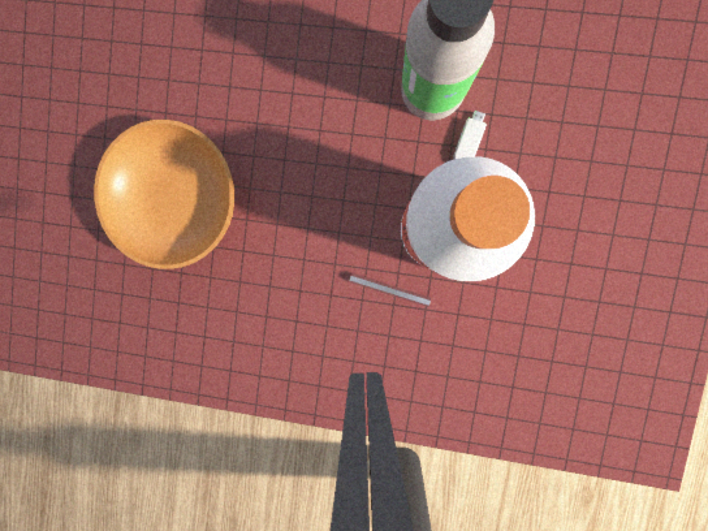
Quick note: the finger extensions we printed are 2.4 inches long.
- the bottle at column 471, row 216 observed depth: 6.1 inches
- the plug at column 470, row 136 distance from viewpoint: 10.7 inches
